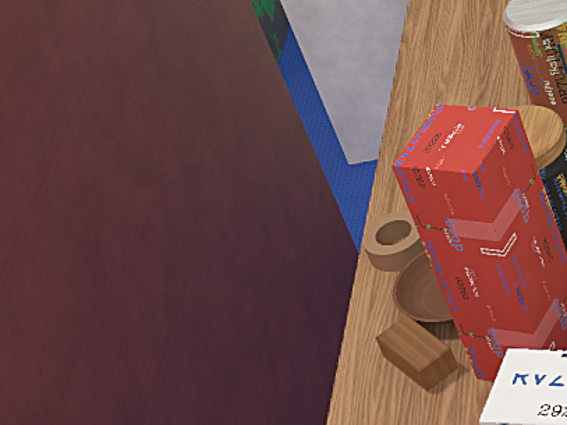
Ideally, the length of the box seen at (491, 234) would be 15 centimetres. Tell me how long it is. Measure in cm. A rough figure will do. 19 centimetres
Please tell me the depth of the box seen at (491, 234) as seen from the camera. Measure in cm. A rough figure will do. 112 centimetres
